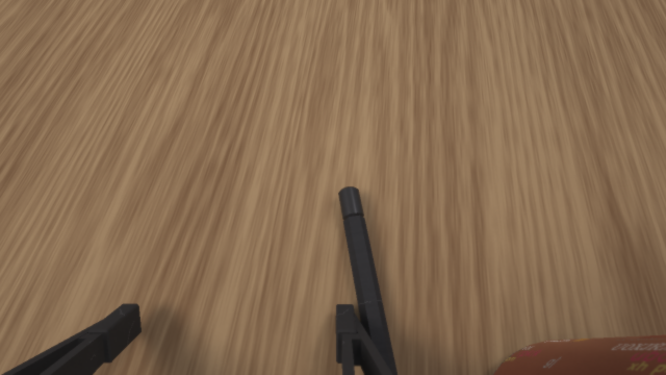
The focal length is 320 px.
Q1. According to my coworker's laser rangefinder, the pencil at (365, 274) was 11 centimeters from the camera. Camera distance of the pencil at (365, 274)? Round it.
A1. 11 centimeters

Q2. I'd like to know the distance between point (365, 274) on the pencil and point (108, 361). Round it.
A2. 8 centimeters

